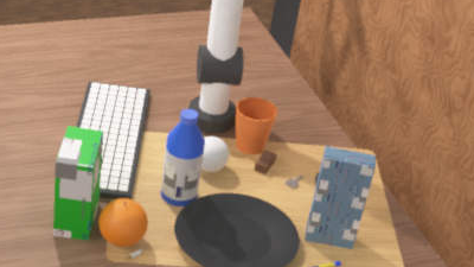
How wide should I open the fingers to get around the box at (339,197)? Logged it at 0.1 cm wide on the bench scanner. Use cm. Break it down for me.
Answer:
0.1 cm can't be right, so I'll go by the picture.
Depth ≈ 171.8 cm
Endpoints: (314, 191), (364, 203)
Size in the image = √((364 - 314)² + (203 - 191)²) = 51 px
Focal length ≈ 1000 px
Actual size = depth × size in the image / focal length = 171.8 × 51 / 1000 = 8.8 cm
